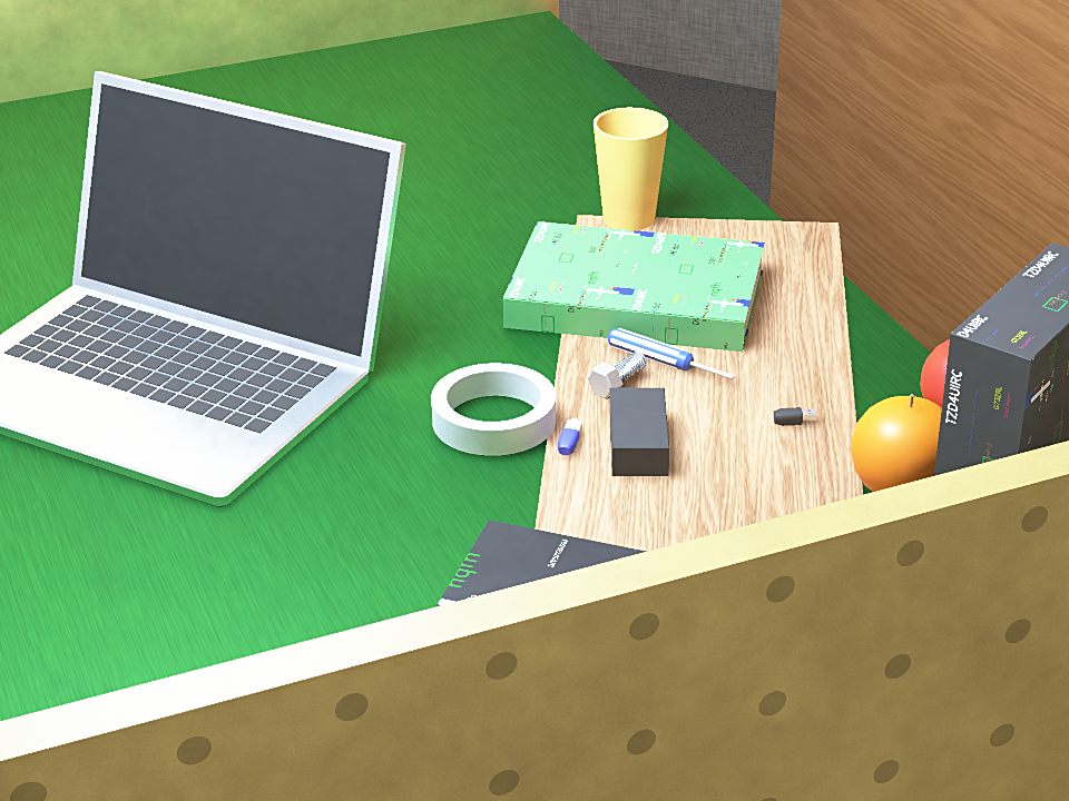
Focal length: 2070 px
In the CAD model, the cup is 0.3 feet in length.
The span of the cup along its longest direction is 0.3 feet.
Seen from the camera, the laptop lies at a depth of 4.7 feet.
